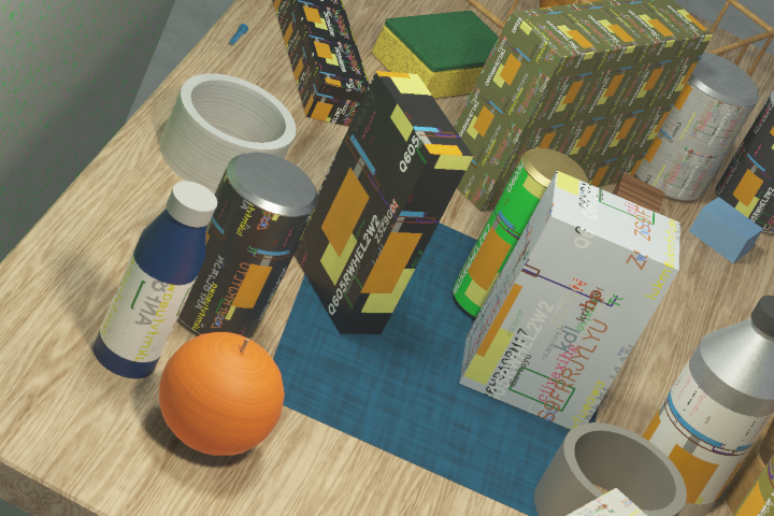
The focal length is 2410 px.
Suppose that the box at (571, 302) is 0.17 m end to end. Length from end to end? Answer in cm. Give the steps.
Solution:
Physical span = 17.0 cm (as stated)
No estimate is needed, so the answer is 17.0 cm.
